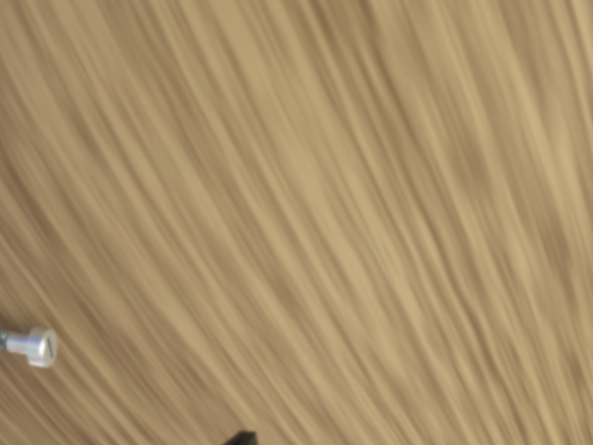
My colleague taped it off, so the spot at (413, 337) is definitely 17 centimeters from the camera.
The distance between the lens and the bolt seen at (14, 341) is 18 centimeters.
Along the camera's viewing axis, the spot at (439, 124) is 14 centimeters out.
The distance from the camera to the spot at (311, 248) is 16 centimeters.
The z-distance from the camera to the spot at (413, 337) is 17 centimeters.
